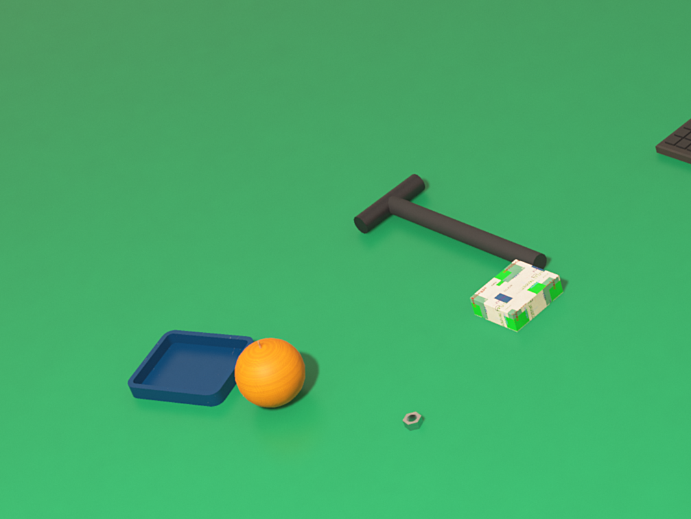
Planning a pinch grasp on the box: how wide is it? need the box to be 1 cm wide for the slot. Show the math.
Depth ≈ 221.3 cm
Edges: (487, 319), (545, 270)
Size in the image = √((545 − 487)² + (319 − 270)²) = 76 px
Focal length ≈ 1820 px
True size = depth × size in the image ÷ focal length = 221.3 × 76 ÷ 1820 = 9.2 cm
